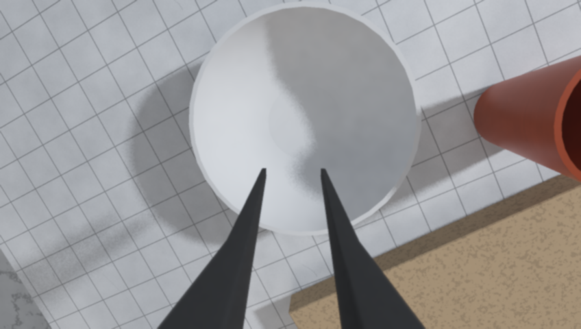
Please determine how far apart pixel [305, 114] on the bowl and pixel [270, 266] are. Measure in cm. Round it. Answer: 14 cm
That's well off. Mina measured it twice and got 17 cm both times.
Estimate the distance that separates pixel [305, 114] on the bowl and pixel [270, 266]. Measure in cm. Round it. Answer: 17 cm
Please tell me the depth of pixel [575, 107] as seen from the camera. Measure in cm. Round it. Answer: 25 cm
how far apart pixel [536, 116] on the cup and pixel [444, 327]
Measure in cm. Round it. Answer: 22 cm
